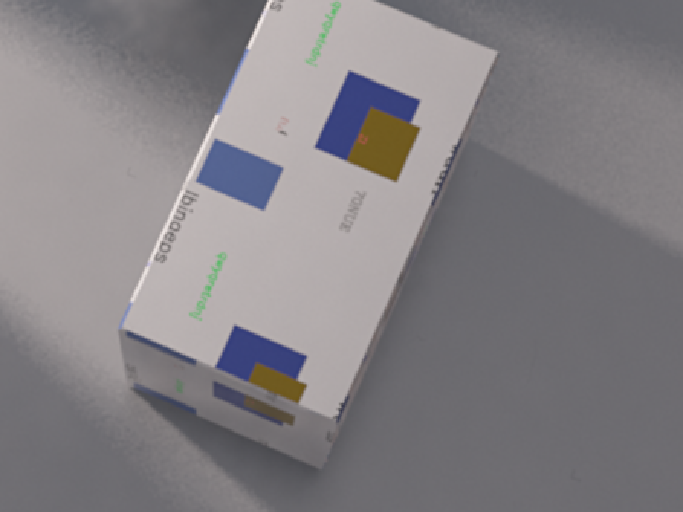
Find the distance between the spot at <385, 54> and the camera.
about 64.5 centimeters

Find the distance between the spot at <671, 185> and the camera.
about 72.4 centimeters

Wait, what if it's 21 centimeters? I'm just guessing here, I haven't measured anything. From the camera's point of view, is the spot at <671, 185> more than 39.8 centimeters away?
yes

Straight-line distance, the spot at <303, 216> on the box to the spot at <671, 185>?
about 14.3 centimeters

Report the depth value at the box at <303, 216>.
about 63.2 centimeters

